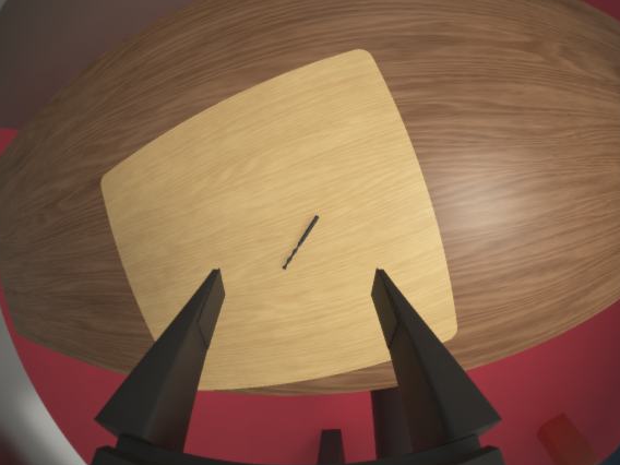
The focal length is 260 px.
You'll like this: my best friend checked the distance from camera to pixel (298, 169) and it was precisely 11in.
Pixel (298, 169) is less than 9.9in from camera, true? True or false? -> false
